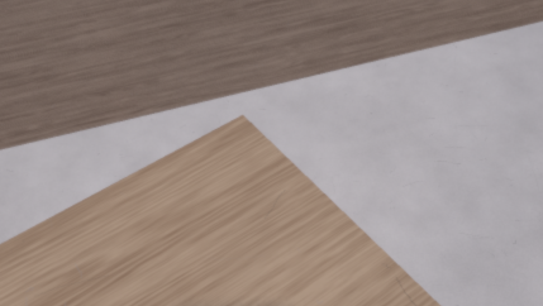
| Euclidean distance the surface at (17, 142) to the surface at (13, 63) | 36.4 centimetres |
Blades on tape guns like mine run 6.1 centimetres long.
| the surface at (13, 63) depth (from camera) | 187.4 centimetres |
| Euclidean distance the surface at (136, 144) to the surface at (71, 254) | 8.3 centimetres |
